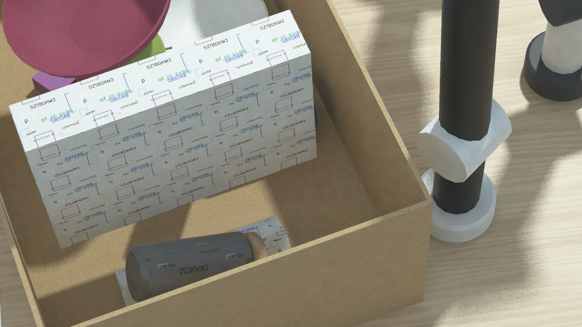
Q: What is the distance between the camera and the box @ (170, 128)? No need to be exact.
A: Its depth is about 1.5 meters.
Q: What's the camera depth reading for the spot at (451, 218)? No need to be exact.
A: Roughly 1.7 meters from the viewpoint.
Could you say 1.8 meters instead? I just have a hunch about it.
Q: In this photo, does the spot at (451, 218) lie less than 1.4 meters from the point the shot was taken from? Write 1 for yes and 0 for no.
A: 0
